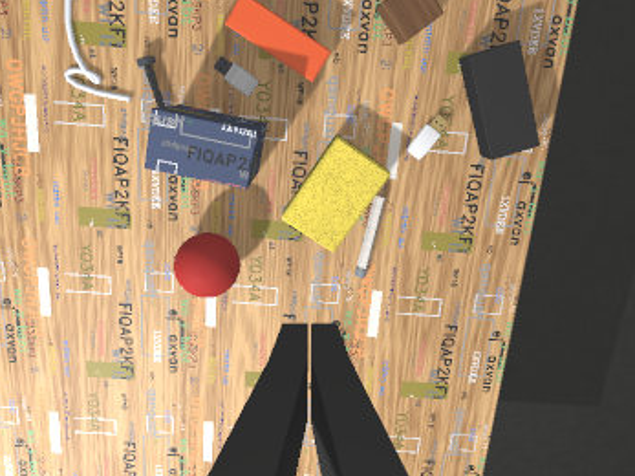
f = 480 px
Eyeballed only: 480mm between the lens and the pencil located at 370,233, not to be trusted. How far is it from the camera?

Close to 434mm.

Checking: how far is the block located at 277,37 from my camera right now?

About 365mm.

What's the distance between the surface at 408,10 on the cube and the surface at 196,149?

About 190mm, straight-line.

